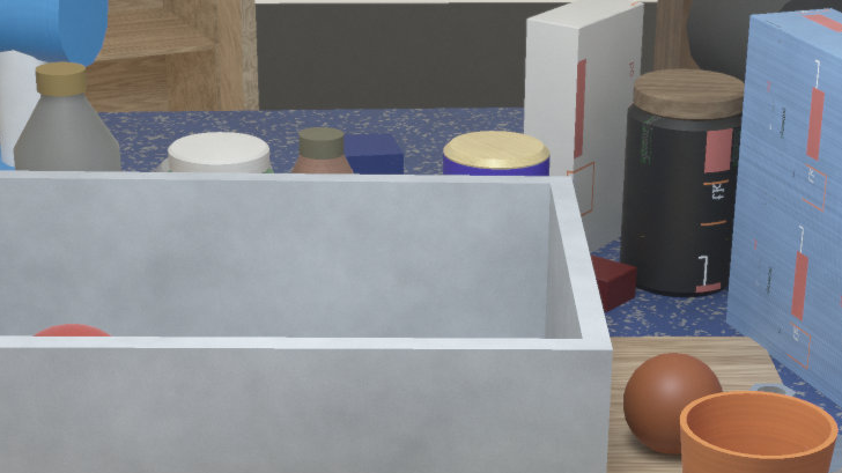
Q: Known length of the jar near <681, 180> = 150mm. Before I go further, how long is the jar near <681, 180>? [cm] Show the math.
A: Actual span = 15.0 cm (from the question)
Answer: 15.0 cm
